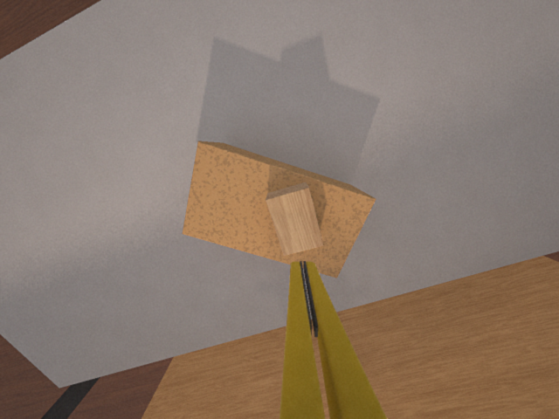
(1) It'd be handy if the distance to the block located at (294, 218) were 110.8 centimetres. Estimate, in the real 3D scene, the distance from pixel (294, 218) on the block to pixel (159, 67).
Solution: 25.5 centimetres
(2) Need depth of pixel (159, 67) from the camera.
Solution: 23.9 centimetres
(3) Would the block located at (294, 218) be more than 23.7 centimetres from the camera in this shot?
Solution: no
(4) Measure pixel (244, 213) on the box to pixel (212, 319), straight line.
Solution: 27.2 centimetres
